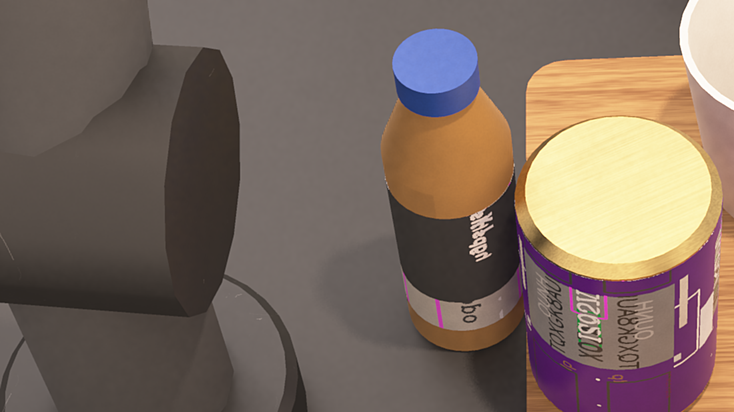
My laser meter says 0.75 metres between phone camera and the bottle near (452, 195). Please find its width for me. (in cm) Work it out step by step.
Depth = 75.0 cm (as stated)
Endpoints: (388, 196), (515, 183)
Apparent size = sqrt((515 - 388)**2 + (196 - 183)**2) = 128 px
Focal length ~ 2010 px
True size = depth * apparent size / focal length = 75.0 * 128 / 2010 = 4.8 cm
